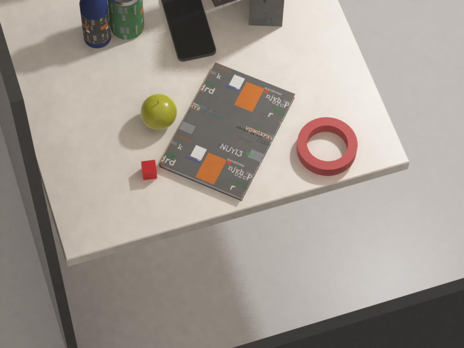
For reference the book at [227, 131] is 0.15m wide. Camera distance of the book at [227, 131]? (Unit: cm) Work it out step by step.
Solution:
Actual size: about 15.0 cm (as stated)
Opposite edges: (188, 110), (267, 151)
Size in the image = sqrt((267 - 188)^2 + (151 - 110)^2) = 89 px
Focal length: about 1410 px
Depth = focal length * actual size / size in the image = 1410 * 15.0 / 89 = 237.6 cm
